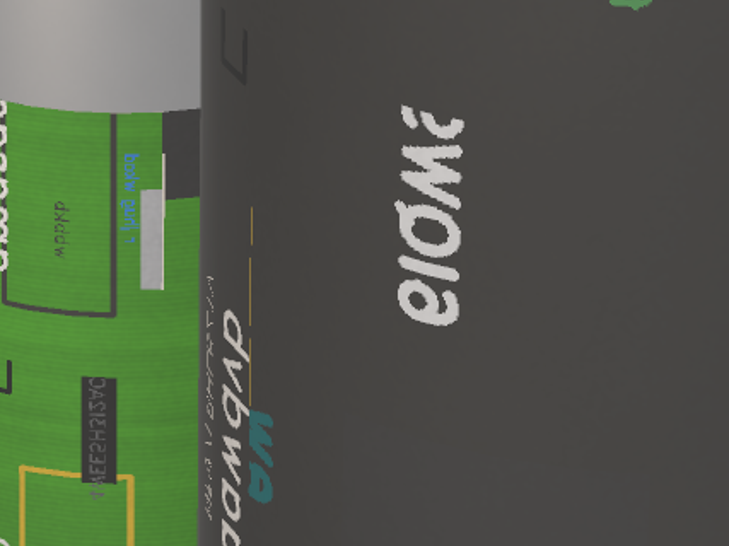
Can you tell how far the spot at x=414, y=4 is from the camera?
524 mm
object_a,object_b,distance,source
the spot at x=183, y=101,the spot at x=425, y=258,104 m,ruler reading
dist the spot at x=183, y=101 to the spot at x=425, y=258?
About 104 mm, going by the photo. Is 104 m a typo?
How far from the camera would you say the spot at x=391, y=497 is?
546 mm
